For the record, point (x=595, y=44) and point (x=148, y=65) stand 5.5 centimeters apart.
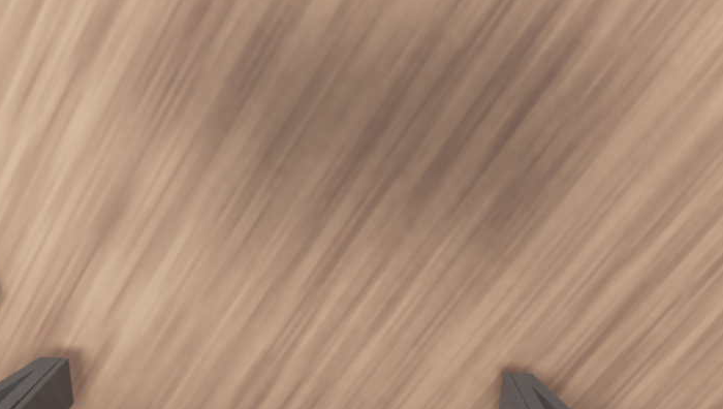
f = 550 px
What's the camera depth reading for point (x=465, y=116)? ~7 centimeters
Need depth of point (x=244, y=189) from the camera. ~7.3 centimeters
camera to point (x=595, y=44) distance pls ~6.8 centimeters
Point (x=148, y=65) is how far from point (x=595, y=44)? 5.5 centimeters
